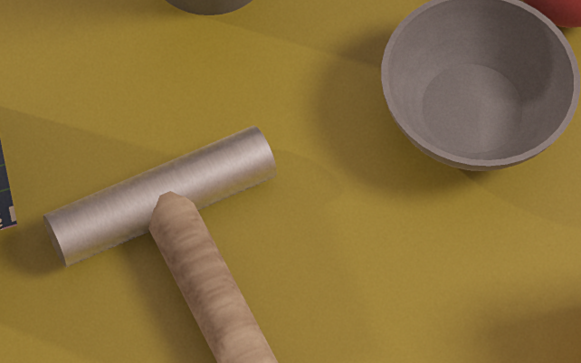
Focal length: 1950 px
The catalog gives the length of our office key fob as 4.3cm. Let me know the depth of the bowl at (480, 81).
~97.1cm.
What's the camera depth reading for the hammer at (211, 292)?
~89.1cm.
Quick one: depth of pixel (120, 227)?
~90.8cm.
